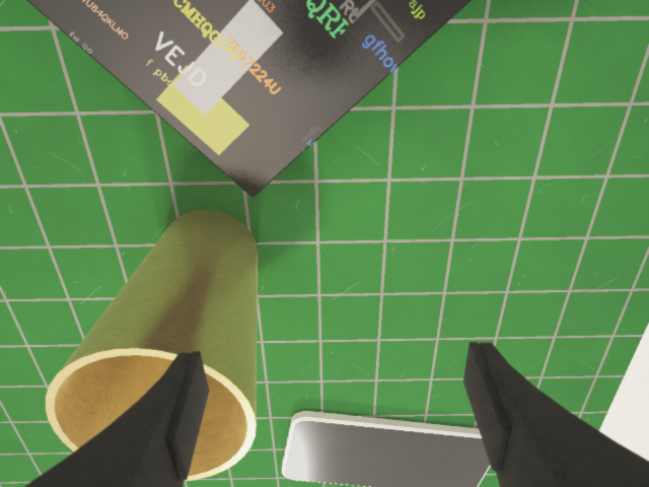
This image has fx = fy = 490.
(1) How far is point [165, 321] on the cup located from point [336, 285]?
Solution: 132 mm
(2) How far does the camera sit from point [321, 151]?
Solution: 243 mm
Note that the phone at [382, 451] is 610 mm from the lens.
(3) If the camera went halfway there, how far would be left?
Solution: 305 mm
